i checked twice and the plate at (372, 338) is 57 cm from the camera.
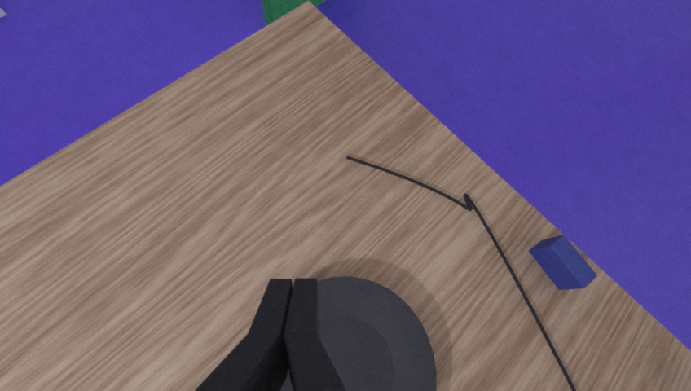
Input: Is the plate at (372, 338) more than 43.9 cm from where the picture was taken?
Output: Yep.
